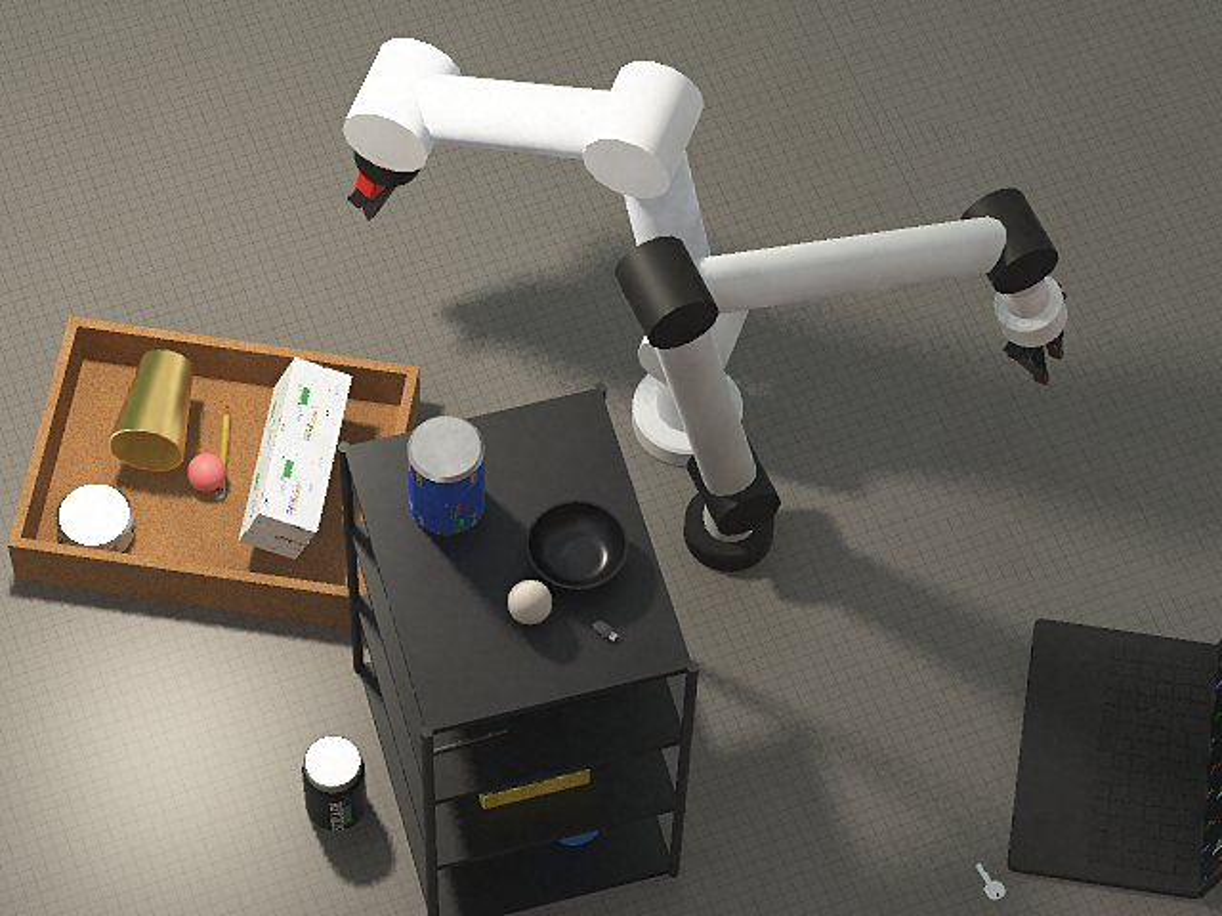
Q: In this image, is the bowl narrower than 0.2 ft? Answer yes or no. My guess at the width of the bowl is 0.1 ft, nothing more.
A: No
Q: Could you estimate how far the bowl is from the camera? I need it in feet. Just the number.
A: 12.2
